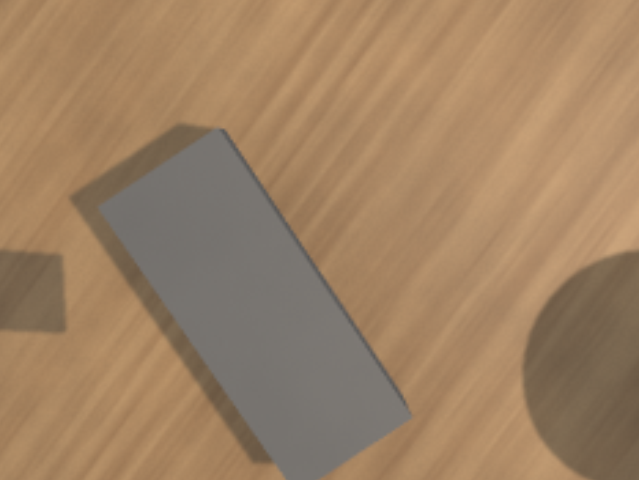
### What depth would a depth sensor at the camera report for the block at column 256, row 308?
Approximately 230 mm.

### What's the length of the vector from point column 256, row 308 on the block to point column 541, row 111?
Approximately 111 mm.

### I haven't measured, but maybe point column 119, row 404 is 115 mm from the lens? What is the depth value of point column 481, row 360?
Approximately 258 mm.

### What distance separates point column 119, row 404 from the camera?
Approximately 256 mm.

